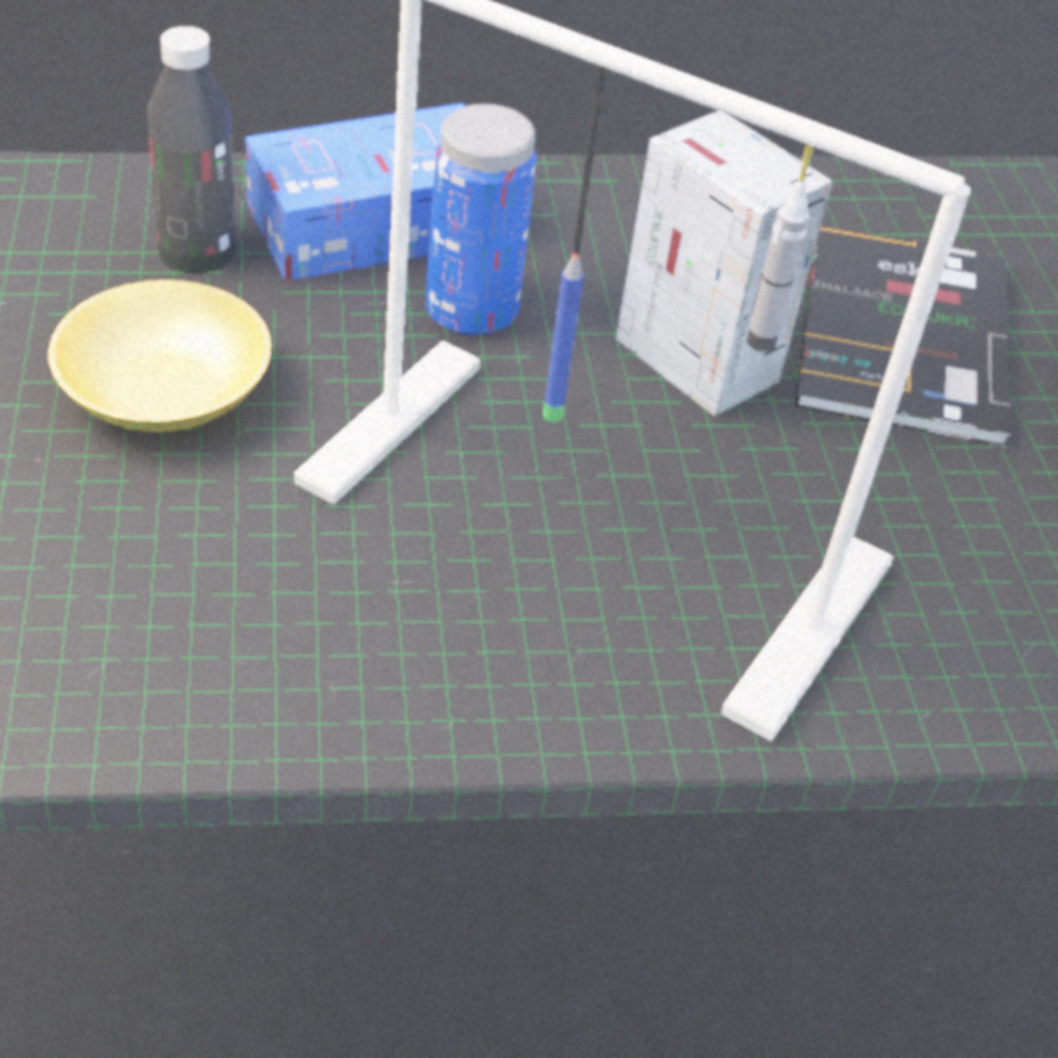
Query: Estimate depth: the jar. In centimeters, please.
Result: 103.1
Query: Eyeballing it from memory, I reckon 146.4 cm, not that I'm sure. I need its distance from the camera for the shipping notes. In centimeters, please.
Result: 103.1
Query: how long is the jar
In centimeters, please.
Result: 15.3
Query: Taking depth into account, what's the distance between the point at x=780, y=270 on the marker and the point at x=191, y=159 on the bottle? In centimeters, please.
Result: 44.9
